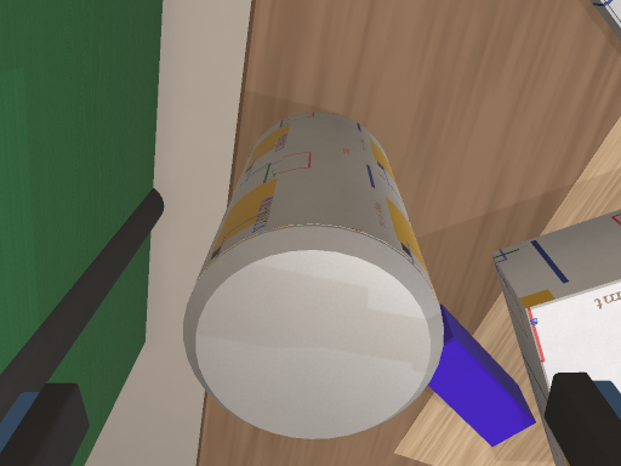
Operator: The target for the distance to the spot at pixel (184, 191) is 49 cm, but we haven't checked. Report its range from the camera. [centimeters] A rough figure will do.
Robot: Roughly 105 cm.
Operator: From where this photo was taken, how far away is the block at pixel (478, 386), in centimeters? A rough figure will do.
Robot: Roughly 25 cm.
